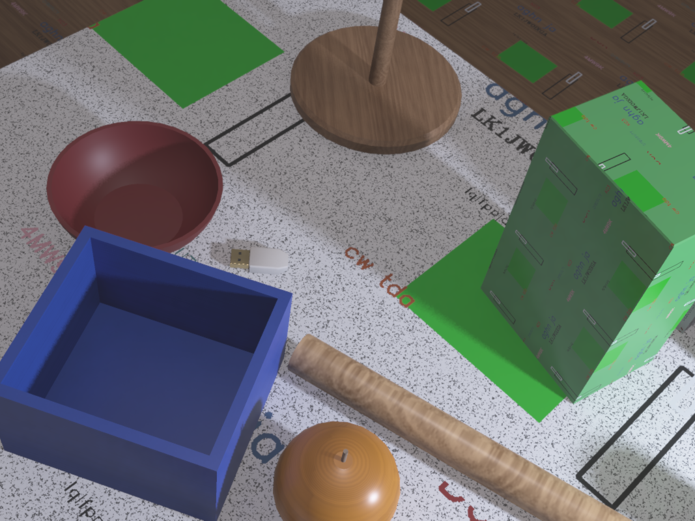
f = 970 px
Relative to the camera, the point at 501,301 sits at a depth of 62 centimeters.
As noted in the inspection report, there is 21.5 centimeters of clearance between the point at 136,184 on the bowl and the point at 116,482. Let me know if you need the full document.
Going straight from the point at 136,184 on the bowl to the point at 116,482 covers 21.5 centimeters.
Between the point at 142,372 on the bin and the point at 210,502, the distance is 10.2 centimeters.
